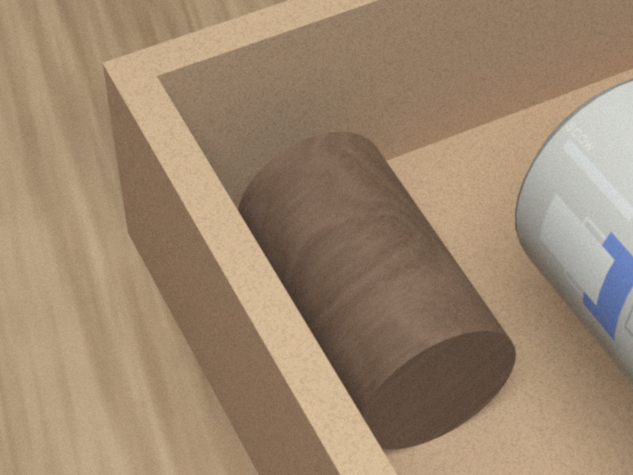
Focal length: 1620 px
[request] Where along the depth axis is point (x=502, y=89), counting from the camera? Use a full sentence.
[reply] In camera coordinates, point (x=502, y=89) has a depth of 53 centimetres.
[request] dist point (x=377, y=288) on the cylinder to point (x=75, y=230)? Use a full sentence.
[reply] From point (x=377, y=288) on the cylinder to point (x=75, y=230) it is 12 centimetres.
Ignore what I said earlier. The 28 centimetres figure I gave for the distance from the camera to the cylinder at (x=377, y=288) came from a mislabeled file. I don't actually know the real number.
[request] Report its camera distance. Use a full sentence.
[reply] Measured from the camera, the cylinder at (x=377, y=288) is 44 centimetres away.
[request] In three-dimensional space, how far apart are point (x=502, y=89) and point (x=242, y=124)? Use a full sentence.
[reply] The vector from point (x=502, y=89) to point (x=242, y=124) has a length of 10 centimetres.
